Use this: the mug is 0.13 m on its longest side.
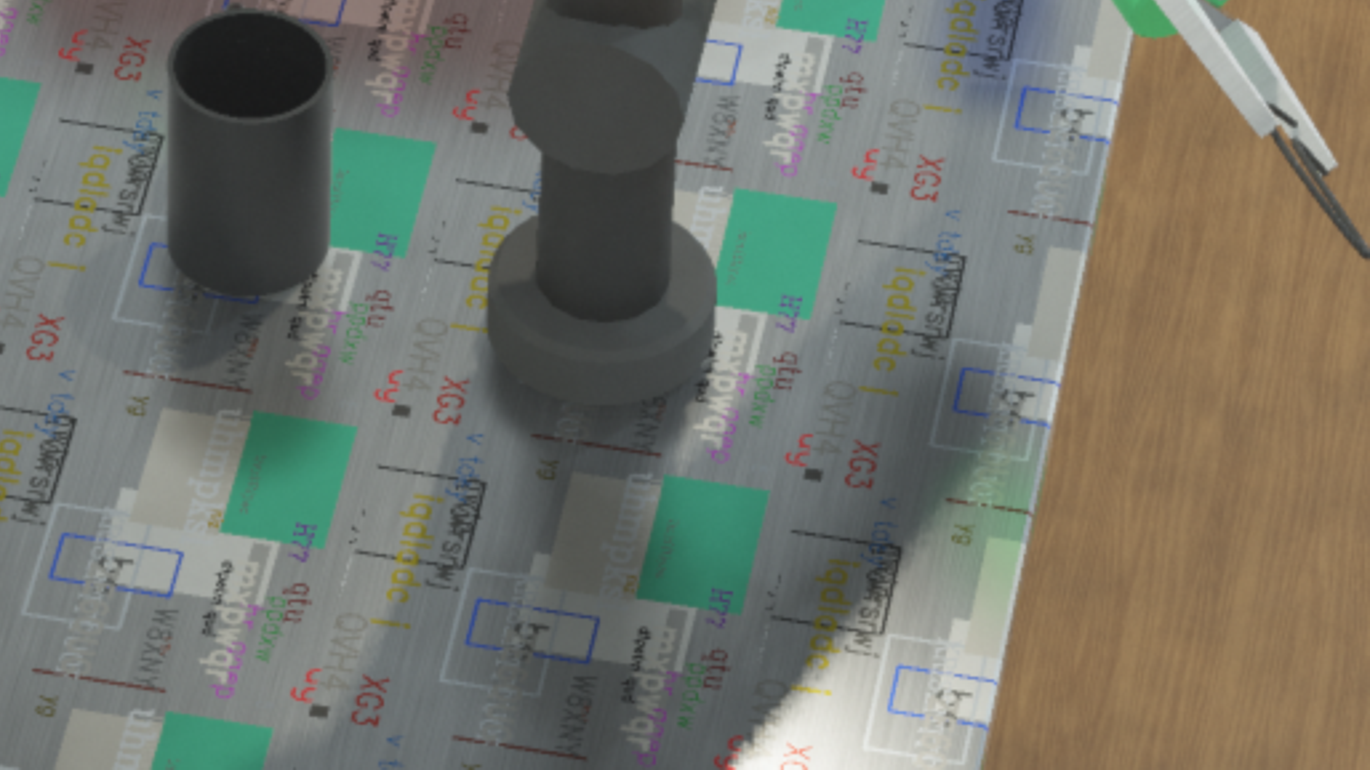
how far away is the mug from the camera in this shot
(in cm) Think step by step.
True size ≈ 13.0 cm, as given
Edges: (249, 9), (249, 294)
Apparent size = 294 − 9 = 285 px
Focal length ≈ 9950 px
Distance from the camera = focal length × true size ÷ apparent size = 9950 × 13.0 ÷ 285 = 453.9 cm
